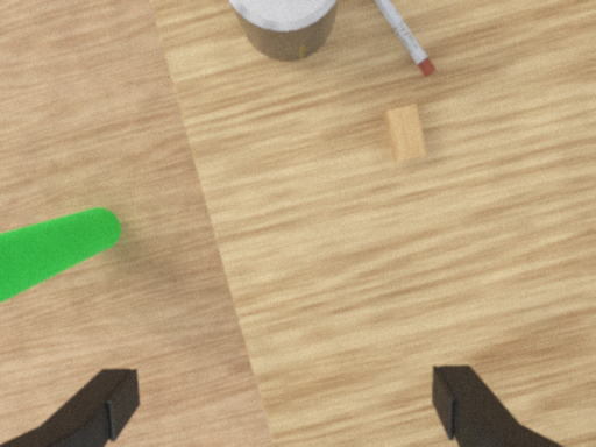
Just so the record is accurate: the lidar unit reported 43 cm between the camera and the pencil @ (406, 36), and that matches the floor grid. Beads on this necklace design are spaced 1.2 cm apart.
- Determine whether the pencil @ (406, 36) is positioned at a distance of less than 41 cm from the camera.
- no
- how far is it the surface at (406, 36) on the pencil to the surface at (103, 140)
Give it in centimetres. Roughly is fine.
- 89 cm
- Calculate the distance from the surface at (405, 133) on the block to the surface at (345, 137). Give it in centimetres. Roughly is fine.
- 5 cm
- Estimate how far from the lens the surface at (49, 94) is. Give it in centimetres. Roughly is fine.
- 112 cm
